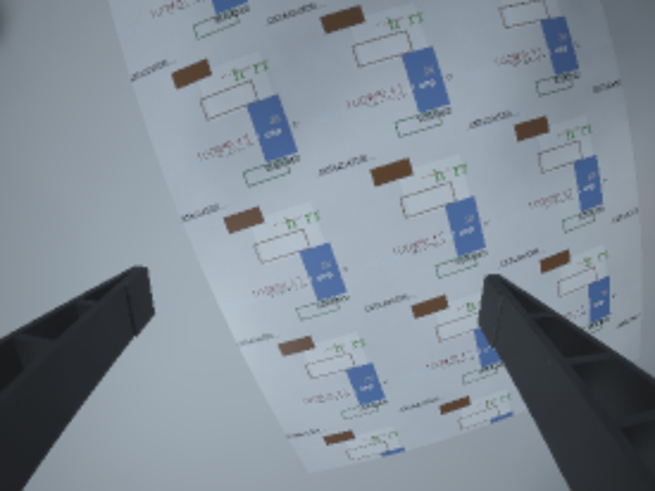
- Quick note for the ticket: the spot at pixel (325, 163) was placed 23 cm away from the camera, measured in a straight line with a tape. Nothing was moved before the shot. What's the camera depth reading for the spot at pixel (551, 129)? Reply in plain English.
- The z-distance from the camera to the spot at pixel (551, 129) is 22.1 cm.
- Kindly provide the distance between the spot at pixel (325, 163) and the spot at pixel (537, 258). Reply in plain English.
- A straight line from the spot at pixel (325, 163) to the spot at pixel (537, 258) would be 14.8 cm long.
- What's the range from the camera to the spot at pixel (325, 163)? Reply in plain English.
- The spot at pixel (325, 163) has a depth from the camera of 23 cm.
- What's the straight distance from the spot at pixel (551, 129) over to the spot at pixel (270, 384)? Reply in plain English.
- The segment joining the spot at pixel (551, 129) and the spot at pixel (270, 384) has a length of 24.6 cm.
